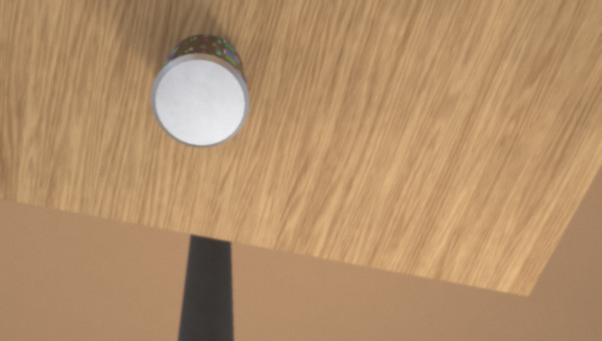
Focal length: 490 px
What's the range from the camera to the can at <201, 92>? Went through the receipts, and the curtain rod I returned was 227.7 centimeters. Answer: around 36.4 centimeters
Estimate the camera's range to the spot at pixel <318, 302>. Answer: around 177.3 centimeters
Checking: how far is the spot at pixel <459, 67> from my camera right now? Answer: around 50.2 centimeters
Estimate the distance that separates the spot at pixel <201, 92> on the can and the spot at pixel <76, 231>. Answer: around 134.6 centimeters
